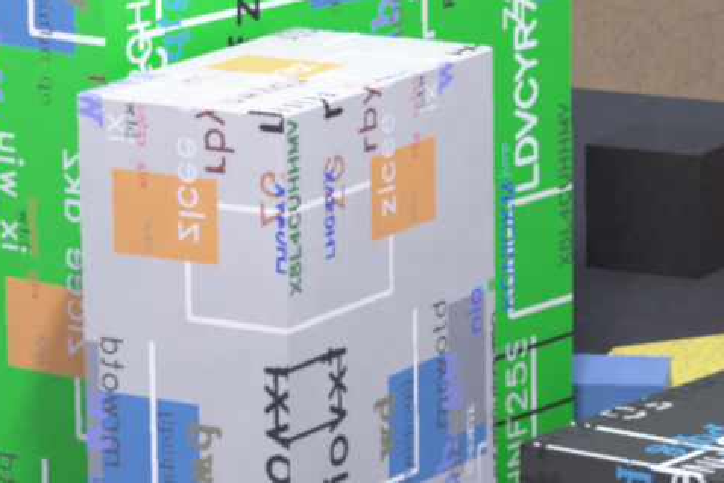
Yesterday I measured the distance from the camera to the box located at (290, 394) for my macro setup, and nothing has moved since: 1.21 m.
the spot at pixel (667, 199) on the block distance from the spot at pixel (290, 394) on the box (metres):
0.56
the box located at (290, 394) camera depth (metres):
1.21
